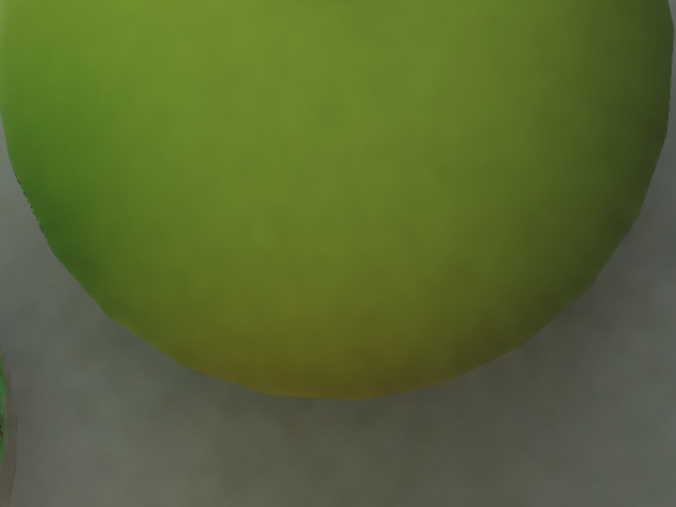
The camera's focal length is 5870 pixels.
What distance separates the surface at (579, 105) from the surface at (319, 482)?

About 6.4 cm.

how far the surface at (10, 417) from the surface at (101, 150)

Approximately 4.9 cm.

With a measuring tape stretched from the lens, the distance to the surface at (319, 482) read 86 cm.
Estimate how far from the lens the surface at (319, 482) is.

It's 86 cm away.

